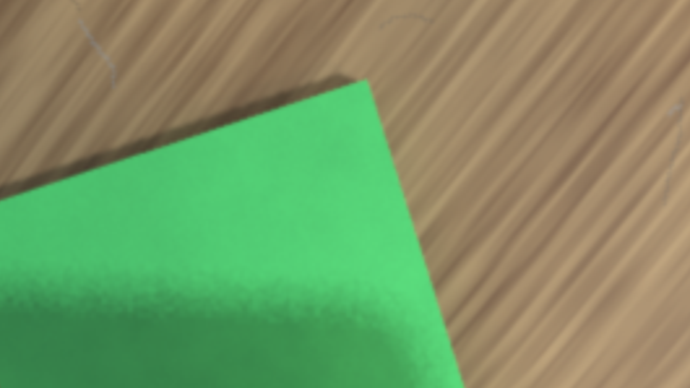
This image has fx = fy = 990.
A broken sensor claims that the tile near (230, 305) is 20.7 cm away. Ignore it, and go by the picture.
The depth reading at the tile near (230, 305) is 15.7 cm.
